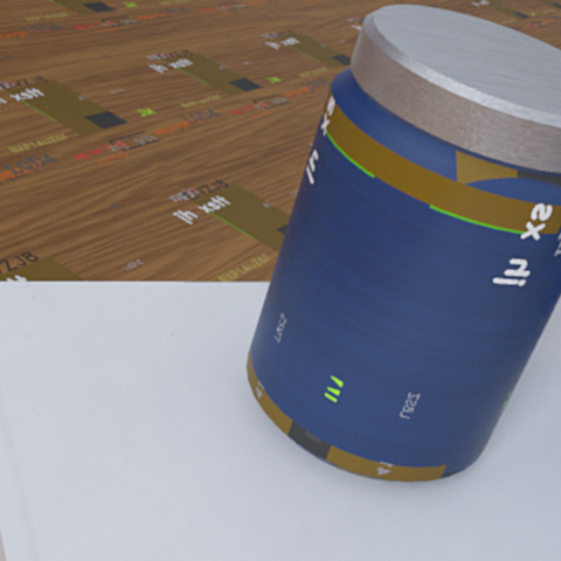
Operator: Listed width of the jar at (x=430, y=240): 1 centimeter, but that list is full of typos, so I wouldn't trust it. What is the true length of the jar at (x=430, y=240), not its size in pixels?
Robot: Approximately 13 centimeters.
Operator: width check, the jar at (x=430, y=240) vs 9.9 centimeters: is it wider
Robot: No.
